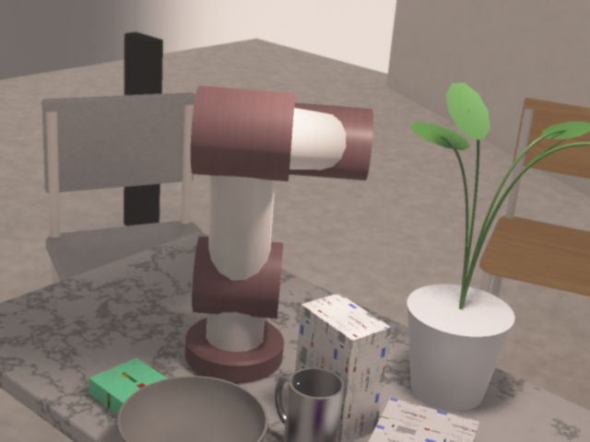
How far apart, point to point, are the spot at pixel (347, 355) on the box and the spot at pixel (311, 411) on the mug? approximately 8.5 centimetres
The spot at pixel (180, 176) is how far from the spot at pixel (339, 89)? approximately 348.3 centimetres
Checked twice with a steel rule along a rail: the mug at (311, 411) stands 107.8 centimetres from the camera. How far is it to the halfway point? 53.9 centimetres
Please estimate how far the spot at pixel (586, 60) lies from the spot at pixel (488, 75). approximately 78.6 centimetres
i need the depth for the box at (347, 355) approximately 111.9 centimetres
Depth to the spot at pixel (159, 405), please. approximately 117.9 centimetres
